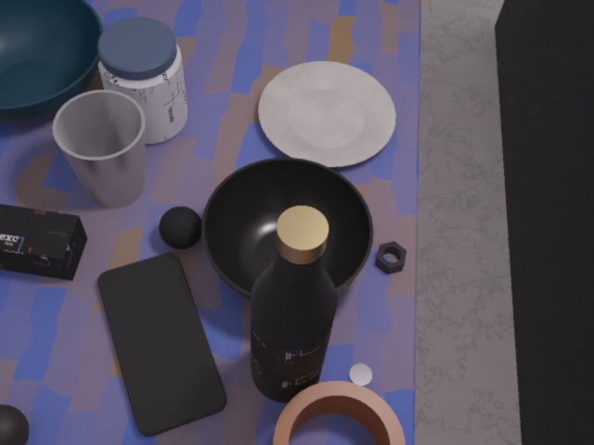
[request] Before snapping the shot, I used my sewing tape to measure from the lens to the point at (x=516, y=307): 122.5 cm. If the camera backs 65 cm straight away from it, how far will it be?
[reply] 187.5 cm
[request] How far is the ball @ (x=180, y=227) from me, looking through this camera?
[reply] 58.5 cm
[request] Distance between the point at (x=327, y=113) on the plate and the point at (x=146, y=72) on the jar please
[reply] 19 cm
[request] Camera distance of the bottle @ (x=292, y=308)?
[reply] 42.2 cm
